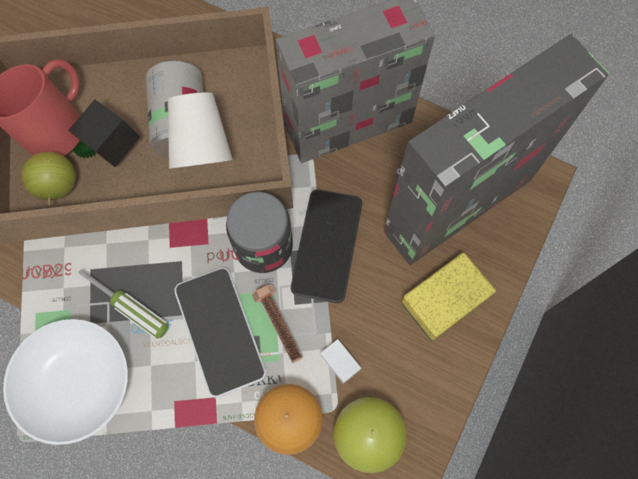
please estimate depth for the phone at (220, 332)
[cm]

85.9 cm

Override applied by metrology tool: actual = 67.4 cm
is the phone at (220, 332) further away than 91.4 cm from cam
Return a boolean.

false

